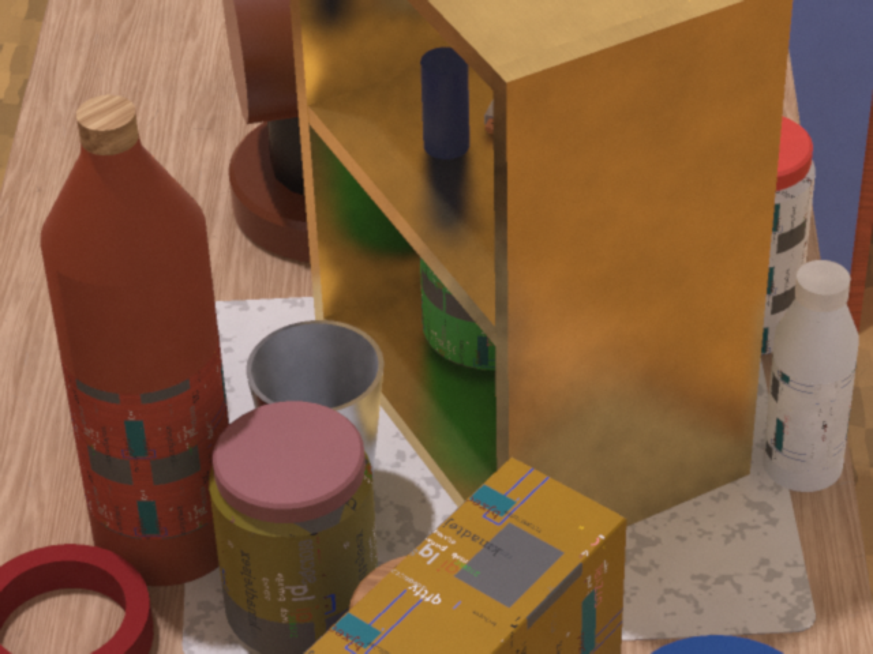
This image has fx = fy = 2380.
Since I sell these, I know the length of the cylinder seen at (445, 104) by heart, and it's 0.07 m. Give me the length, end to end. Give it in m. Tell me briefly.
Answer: Along its longest axis, the cylinder seen at (445, 104) measures 0.07 m.
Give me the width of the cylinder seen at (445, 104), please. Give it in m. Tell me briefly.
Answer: Measured across, the cylinder seen at (445, 104) comes to 0.03 m.
